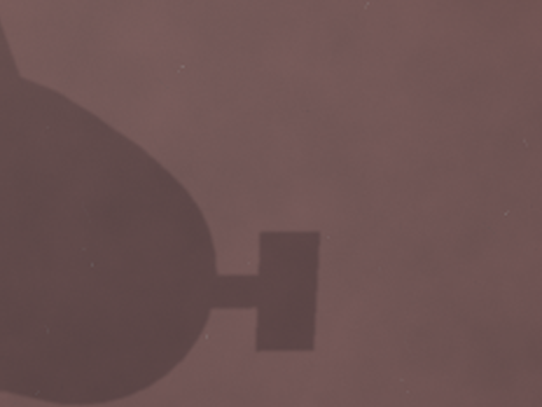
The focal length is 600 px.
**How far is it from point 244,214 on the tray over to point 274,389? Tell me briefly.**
~2.7 in

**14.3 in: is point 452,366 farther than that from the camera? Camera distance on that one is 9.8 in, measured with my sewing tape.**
no

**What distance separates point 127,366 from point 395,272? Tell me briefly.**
4.1 in

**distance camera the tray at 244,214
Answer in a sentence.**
It's 8.4 in away.

